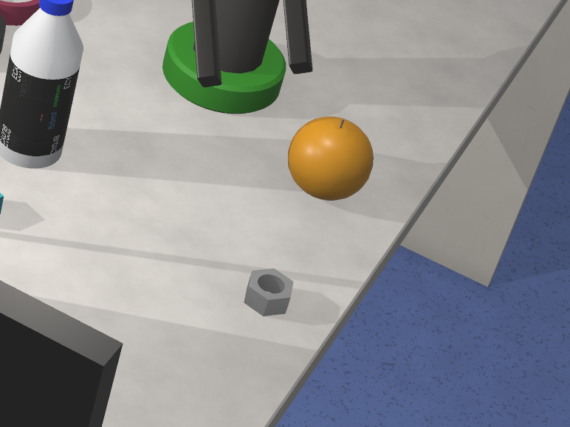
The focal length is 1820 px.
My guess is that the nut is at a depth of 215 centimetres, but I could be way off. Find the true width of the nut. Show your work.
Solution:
Distance from the camera ≈ 161.2 cm
Edges: (247, 285), (289, 298)
Apparent size = √((289 - 247)² + (298 - 285)²) = 44 px
Real size = distance from the camera × apparent size / focal length = 161.2 × 44 / 1820 = 3.9 cm
